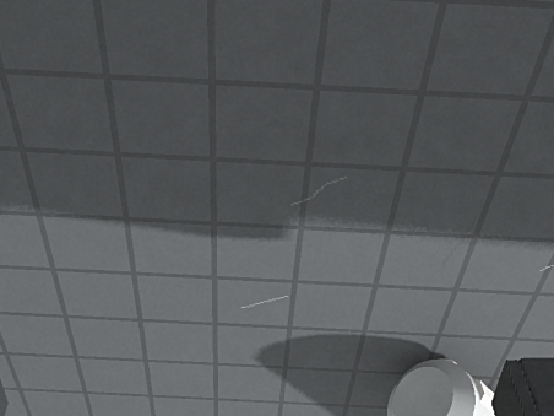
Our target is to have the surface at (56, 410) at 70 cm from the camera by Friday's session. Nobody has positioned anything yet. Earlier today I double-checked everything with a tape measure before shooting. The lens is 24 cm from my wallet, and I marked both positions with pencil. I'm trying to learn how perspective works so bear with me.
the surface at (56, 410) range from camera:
17 cm
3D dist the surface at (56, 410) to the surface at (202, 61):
11 cm
